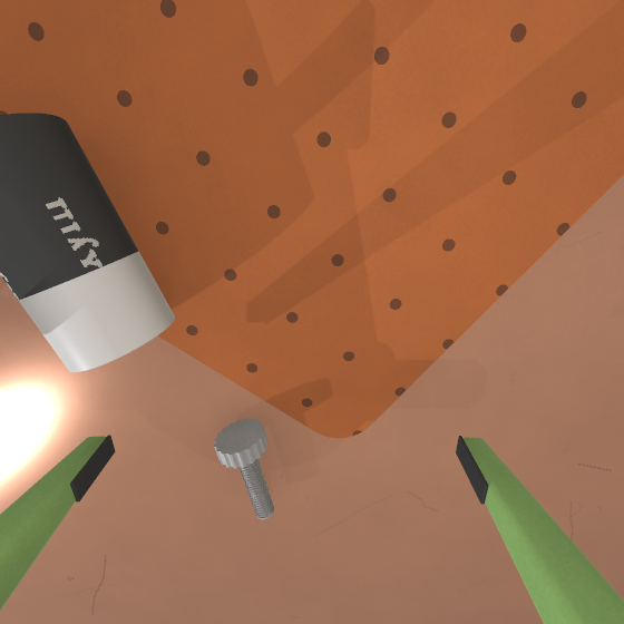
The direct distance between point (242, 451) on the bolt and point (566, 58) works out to 15.5 centimeters.
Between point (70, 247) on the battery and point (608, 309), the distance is 16.9 centimeters.
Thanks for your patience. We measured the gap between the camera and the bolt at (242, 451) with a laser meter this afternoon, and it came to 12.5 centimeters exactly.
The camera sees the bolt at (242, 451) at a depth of 12.5 centimeters.
